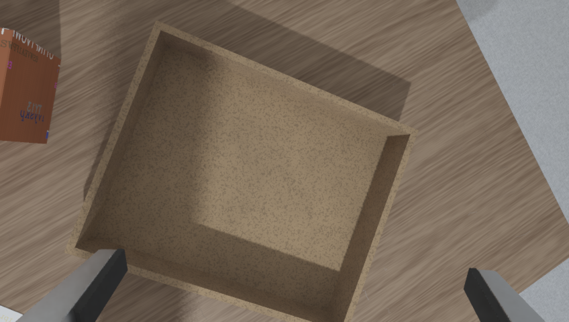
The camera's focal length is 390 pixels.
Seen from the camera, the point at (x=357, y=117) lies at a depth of 38 cm.
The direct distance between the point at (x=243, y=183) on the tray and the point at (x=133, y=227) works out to 11 cm.
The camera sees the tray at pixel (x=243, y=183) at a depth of 39 cm.
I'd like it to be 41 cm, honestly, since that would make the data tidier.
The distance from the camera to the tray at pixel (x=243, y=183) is 39 cm.
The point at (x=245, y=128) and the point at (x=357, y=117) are 11 cm apart.
